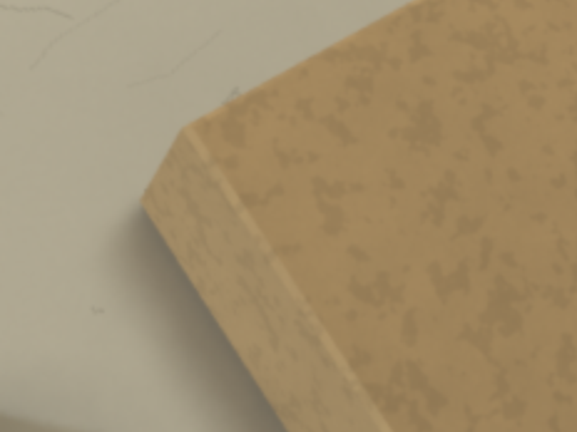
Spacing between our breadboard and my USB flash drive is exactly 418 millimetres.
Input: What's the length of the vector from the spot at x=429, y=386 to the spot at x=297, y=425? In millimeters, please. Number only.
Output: 26
